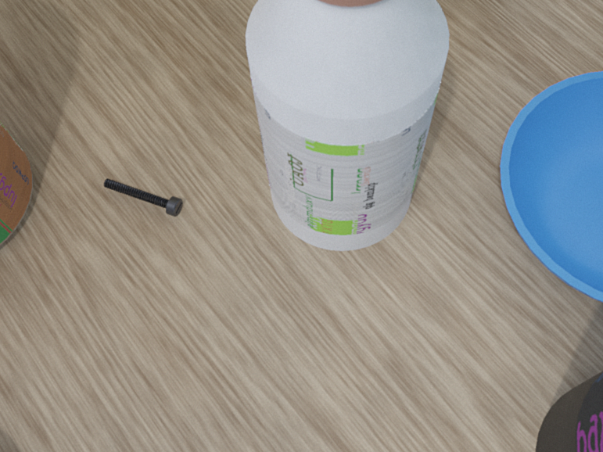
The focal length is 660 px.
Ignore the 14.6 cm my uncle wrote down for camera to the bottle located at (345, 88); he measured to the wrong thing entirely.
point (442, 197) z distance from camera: 26.2 cm
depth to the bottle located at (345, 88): 16.8 cm
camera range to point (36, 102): 28.8 cm
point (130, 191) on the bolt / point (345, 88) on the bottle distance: 12.5 cm
